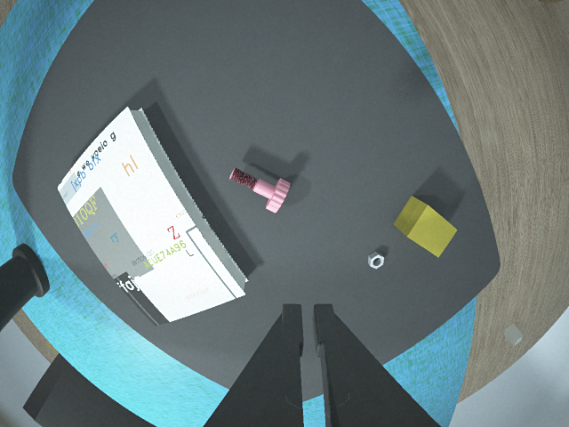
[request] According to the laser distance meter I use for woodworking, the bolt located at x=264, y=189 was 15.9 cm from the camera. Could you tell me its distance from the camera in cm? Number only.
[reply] 15.9
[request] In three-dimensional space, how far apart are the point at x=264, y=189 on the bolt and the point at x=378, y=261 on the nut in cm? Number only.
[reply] 12.3
